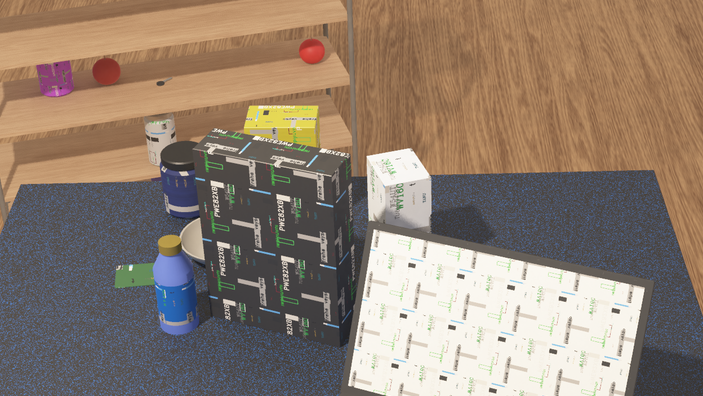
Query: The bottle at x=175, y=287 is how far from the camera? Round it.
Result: 1.8 m
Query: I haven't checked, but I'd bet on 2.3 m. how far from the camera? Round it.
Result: 1.8 m
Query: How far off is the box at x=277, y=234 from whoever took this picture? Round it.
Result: 1.7 m
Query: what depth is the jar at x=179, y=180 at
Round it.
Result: 2 m
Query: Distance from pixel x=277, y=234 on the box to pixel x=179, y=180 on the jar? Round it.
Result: 0.3 m
